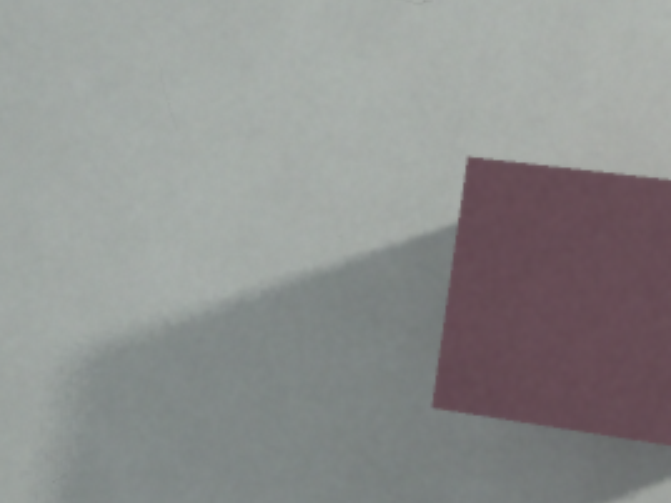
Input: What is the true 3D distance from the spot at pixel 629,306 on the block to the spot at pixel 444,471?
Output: 3.1 inches
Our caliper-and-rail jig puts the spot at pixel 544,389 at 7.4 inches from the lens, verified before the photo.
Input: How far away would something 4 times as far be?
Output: 29.6 inches
